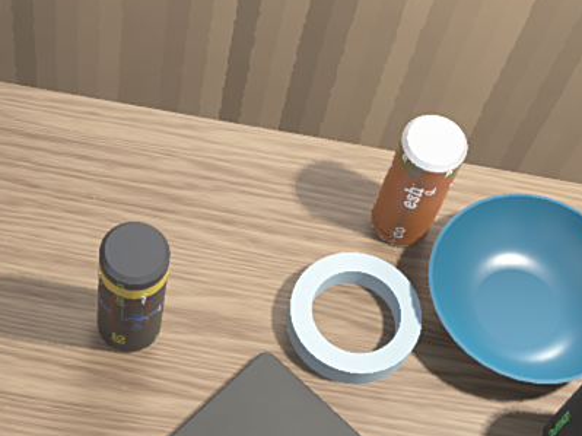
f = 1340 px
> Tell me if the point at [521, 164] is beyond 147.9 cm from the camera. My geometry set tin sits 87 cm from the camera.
Yes
